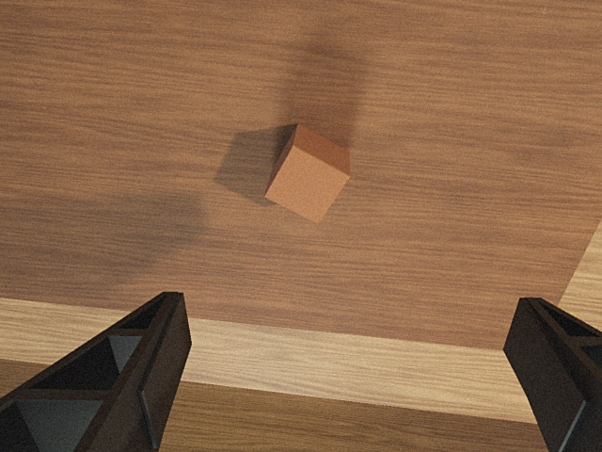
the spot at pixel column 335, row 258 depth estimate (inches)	9
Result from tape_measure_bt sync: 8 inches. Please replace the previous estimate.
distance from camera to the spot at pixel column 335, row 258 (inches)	8
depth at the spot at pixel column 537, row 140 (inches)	7
